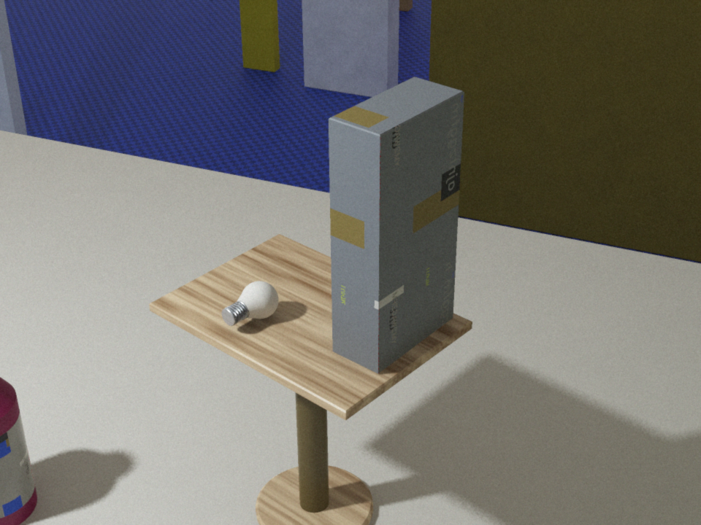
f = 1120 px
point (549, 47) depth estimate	246.3 centimetres
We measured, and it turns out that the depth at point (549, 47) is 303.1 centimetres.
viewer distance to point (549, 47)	303.1 centimetres
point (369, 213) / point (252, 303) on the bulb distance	17.2 centimetres
